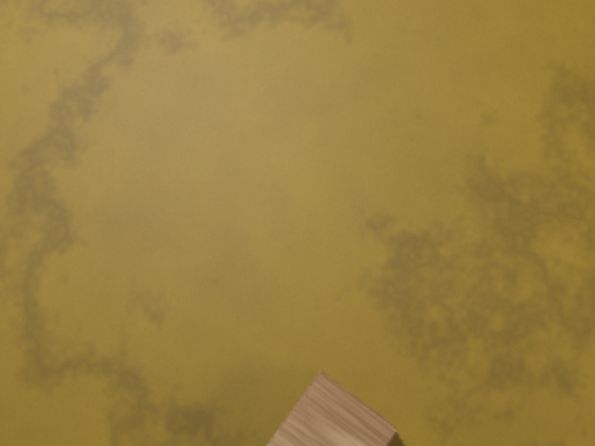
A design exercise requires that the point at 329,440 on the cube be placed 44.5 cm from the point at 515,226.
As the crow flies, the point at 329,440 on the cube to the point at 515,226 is 12.9 cm.
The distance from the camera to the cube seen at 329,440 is 29.6 cm.
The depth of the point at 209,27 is 36.3 cm.
